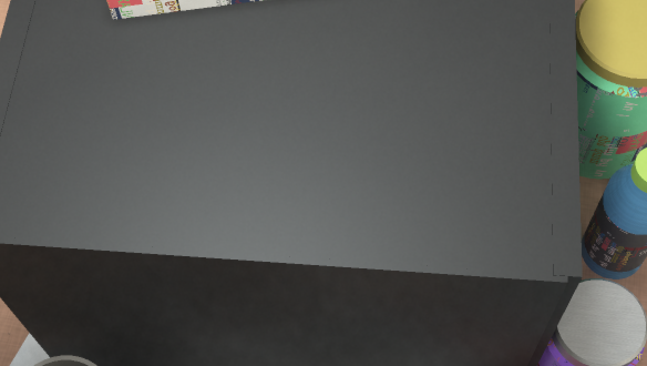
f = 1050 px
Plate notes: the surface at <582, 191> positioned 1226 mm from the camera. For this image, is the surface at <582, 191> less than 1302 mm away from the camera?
Yes.
